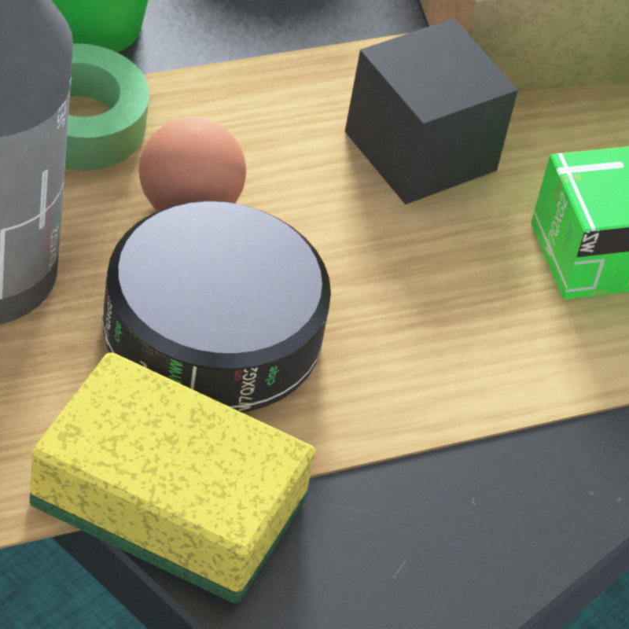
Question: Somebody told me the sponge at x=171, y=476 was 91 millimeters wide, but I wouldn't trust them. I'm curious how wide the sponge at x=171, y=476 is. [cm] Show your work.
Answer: Depth ≈ 85.2 cm
Endpoints: (130, 553), (206, 396)
Apparent span = √((206 - 130)² + (553 - 396)²) = 174 px
Focal length ≈ 2370 px
Real span = depth · apparent span / focal length = 85.2 · 174 / 2370 = 6.3 cm
